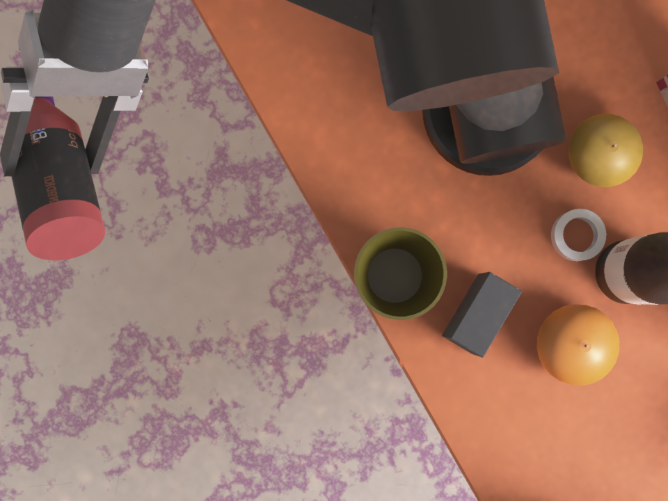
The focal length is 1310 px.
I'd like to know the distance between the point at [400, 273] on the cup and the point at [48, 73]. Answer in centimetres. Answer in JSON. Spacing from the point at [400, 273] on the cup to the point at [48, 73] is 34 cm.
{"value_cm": 34}
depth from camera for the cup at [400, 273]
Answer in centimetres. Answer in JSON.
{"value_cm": 93.2}
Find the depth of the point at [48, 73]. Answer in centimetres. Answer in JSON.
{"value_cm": 67.5}
